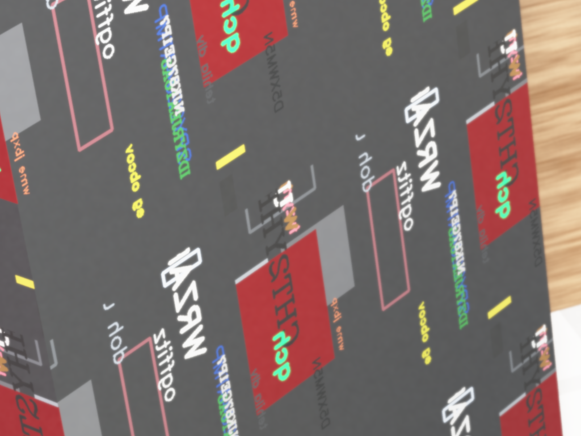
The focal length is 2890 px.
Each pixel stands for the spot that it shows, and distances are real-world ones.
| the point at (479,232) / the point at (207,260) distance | 11.5 centimetres |
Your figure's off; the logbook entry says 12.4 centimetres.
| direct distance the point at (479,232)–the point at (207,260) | 12.4 centimetres |
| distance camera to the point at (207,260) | 78.4 centimetres |
